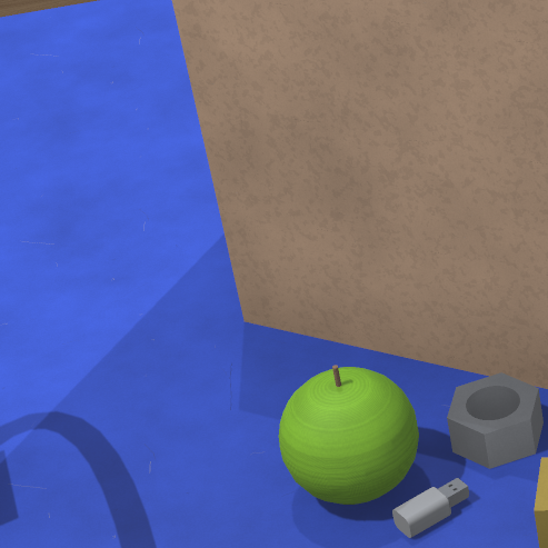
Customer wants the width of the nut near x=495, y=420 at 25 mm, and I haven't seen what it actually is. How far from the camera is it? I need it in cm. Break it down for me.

Physical size ≈ 4.2 cm
Edges: (449, 428), (541, 412)
Size in the image = √((541 − 449)² + (428 − 412)²) = 93 px
Focal length ≈ 2450 px
Distance from the camera = focal length × physical size / size in the image = 2450 × 4.2 / 93 = 110.6 cm
